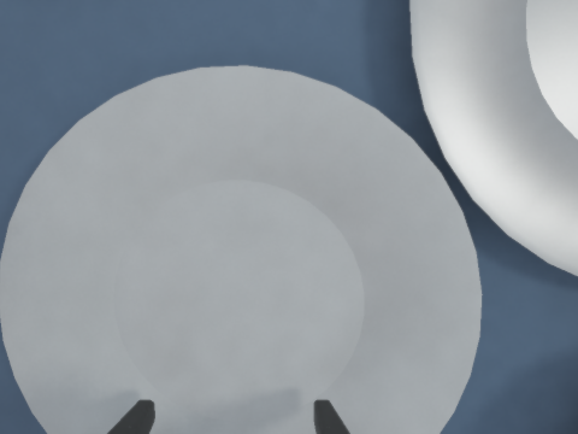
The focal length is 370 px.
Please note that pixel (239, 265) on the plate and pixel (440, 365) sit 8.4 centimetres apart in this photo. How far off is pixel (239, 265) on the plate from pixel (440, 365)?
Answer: 8.4 centimetres
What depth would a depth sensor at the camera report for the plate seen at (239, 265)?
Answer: 14.4 centimetres
